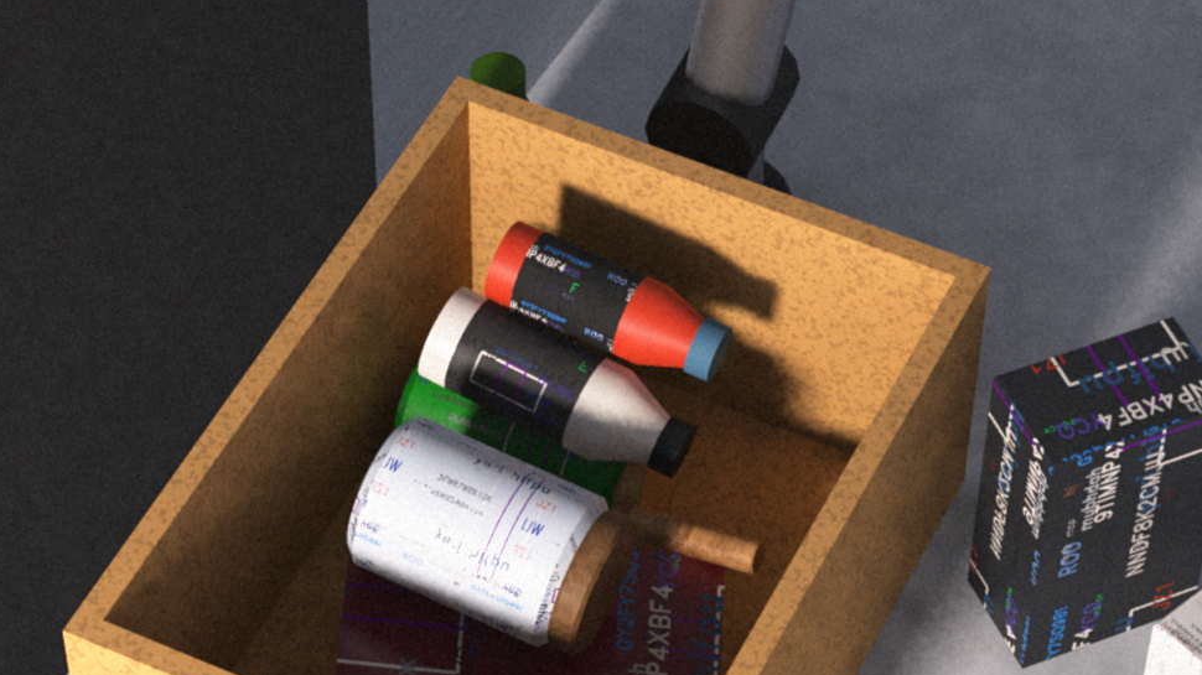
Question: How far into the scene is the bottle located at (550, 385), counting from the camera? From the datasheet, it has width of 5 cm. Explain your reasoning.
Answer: Physical span ≈ 5.0 cm (as stated)
Opposite edges: (538, 434), (582, 345)
Span in pixels = √((582 - 538)² + (434 - 345)²) = 99 px
Focal length ≈ 4070 px
Depth = focal length × physical span / span in pixels = 4070 × 5.0 / 99 = 205.6 cm
